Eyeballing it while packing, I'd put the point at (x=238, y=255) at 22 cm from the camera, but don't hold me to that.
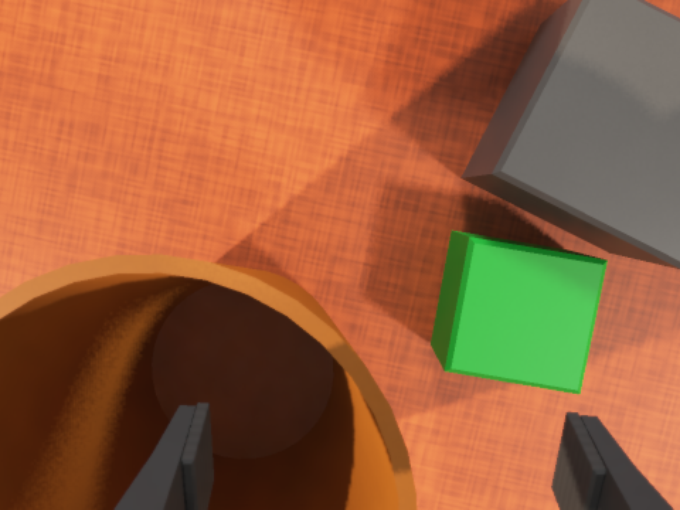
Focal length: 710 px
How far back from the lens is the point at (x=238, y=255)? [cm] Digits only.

21.9

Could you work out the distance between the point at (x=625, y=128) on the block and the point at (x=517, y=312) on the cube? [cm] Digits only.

5.2

